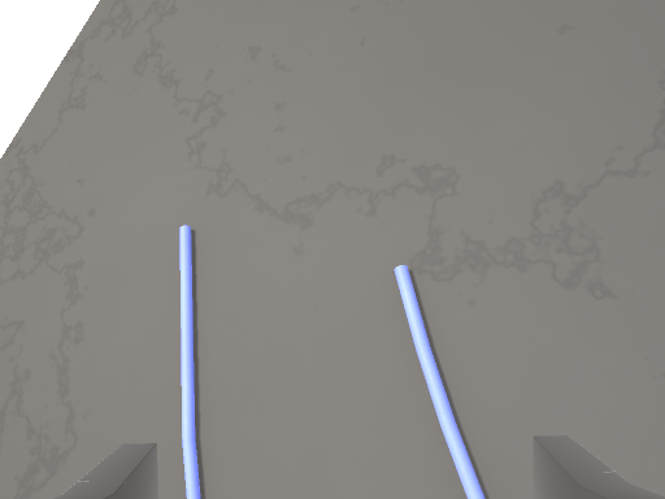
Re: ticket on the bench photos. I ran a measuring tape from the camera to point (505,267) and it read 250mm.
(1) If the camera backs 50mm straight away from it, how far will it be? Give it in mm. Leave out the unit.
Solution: 300
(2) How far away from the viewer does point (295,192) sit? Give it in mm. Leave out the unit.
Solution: 303
